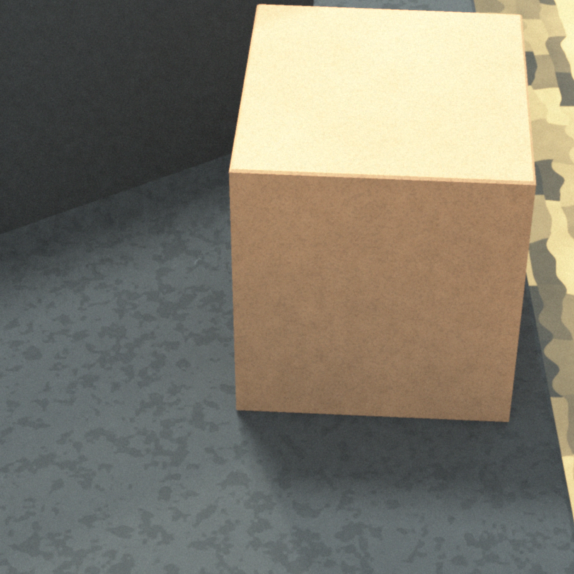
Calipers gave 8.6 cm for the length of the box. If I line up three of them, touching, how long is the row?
25.8 cm
